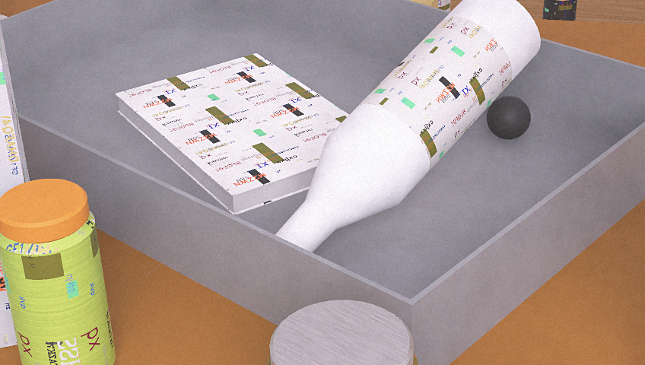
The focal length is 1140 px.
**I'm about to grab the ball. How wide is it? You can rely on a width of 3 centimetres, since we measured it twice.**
I'll go with the given 3 centimetres.

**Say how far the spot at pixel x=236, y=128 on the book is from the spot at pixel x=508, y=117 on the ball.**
I get 18.7 centimetres.

